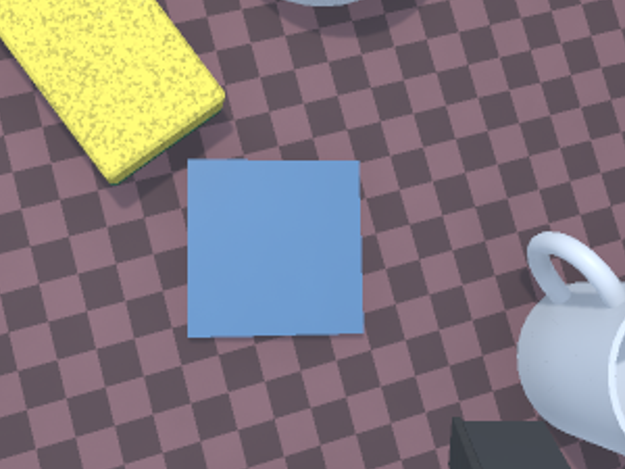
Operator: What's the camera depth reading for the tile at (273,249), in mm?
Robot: 356 mm
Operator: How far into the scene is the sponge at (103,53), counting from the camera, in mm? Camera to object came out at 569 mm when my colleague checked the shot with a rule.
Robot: 569 mm
